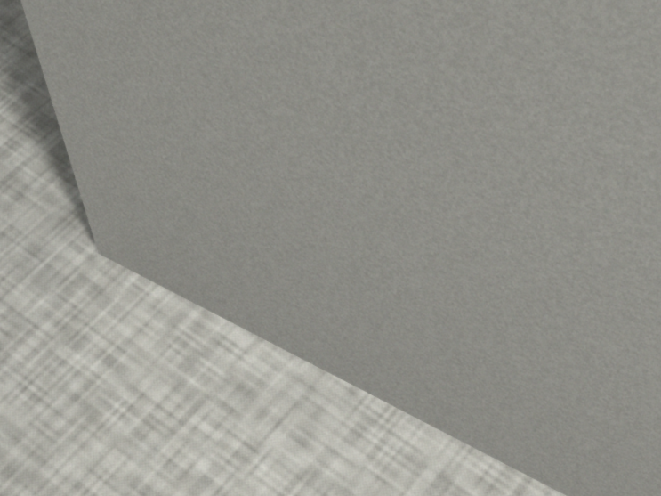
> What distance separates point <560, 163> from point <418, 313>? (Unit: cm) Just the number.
7
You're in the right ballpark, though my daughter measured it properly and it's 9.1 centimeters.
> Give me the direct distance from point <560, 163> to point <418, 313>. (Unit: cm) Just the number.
9.1
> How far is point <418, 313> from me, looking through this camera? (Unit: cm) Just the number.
35.4
